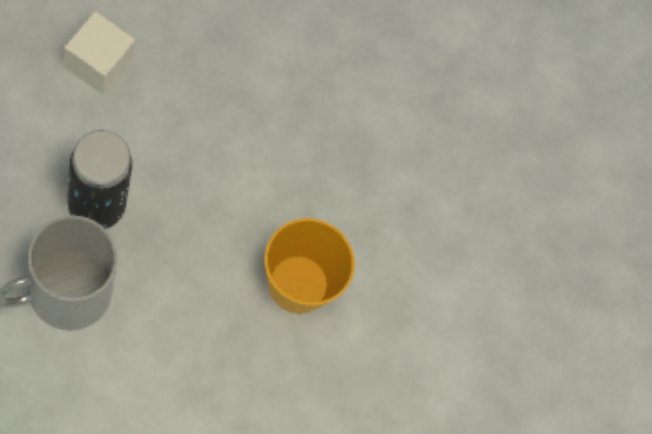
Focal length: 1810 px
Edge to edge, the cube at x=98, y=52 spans 0.06 metres.
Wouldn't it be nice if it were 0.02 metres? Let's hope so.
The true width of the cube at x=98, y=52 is 0.06 metres.
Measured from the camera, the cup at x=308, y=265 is 1.87 metres away.
